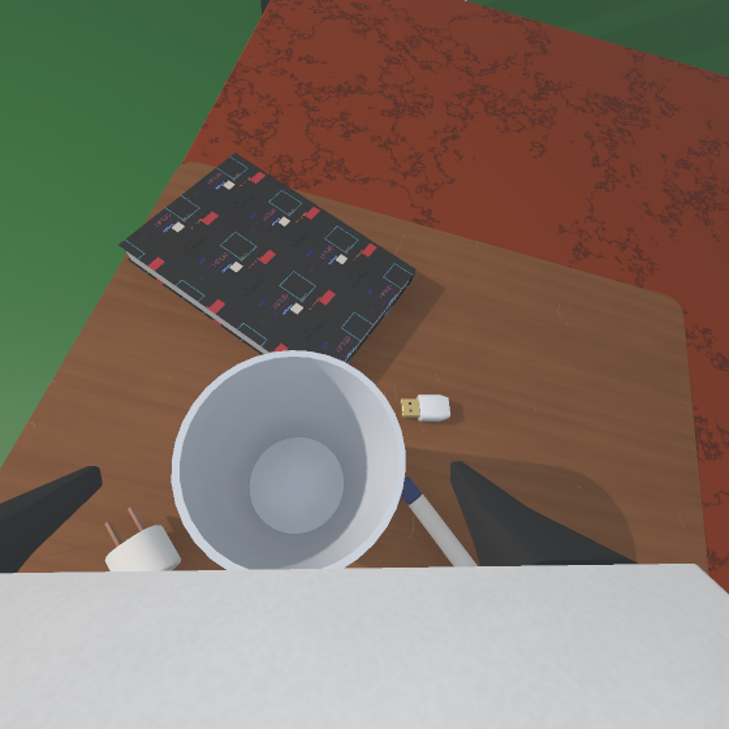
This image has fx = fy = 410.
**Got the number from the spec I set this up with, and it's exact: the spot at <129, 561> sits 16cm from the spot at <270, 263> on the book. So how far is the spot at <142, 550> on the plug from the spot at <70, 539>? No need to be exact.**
4cm.

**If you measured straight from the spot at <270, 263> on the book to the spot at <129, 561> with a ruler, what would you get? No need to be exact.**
16cm.

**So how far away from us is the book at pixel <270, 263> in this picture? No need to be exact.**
24cm.

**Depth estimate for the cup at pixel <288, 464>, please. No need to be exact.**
21cm.

